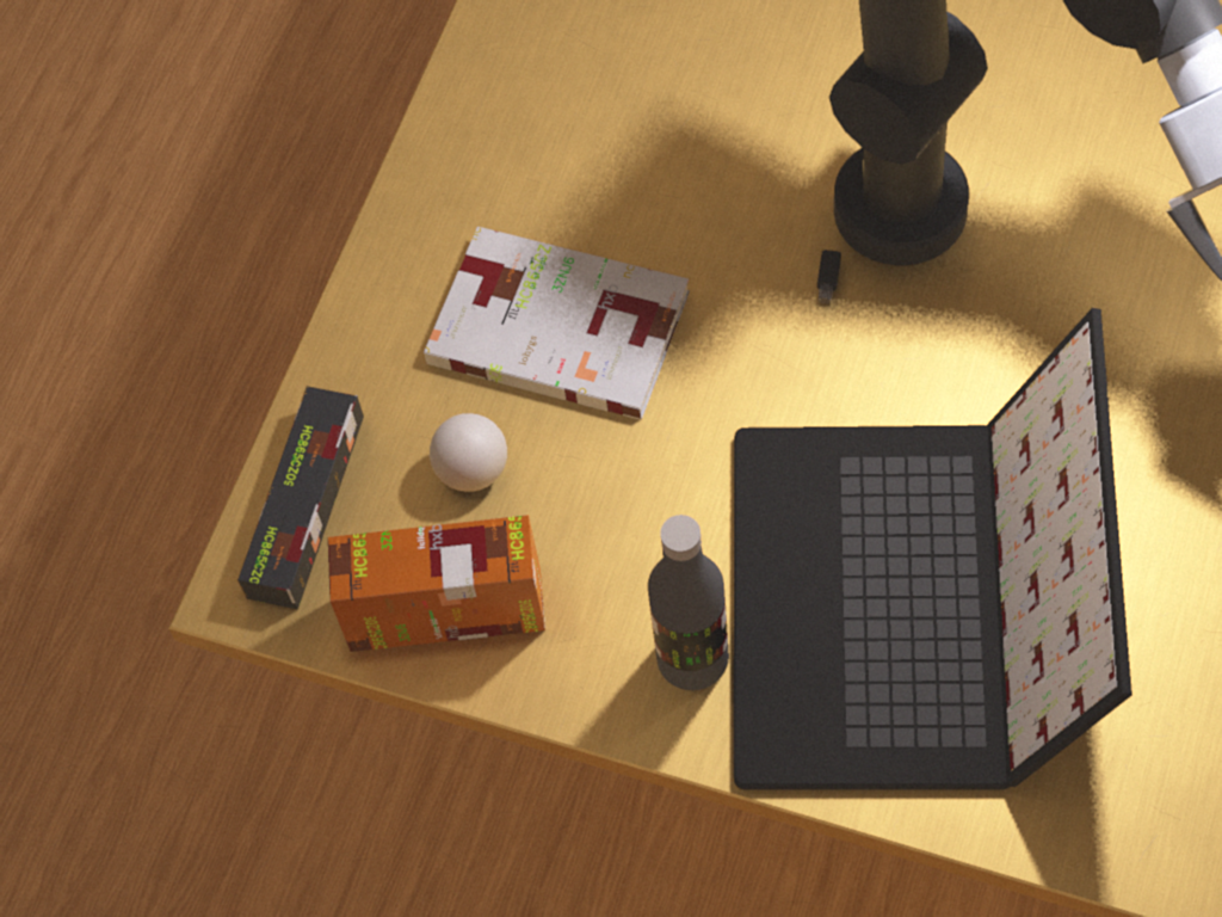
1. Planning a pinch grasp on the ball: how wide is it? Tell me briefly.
roughly 0.06 m
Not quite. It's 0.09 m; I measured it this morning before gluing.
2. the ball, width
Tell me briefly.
0.09 m wide.
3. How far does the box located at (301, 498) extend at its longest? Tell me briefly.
0.27 m end to end.
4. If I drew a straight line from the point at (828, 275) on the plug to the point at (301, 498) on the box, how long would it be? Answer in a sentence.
It comes to 0.71 m.
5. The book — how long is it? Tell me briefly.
0.28 m end to end.
